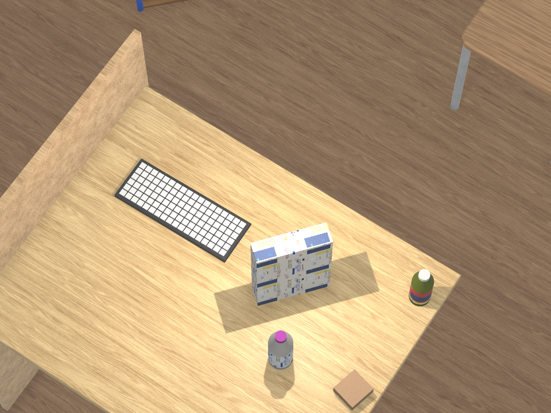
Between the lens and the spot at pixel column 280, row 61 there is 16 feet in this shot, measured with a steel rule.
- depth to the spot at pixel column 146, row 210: 13 feet
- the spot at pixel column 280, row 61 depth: 16 feet
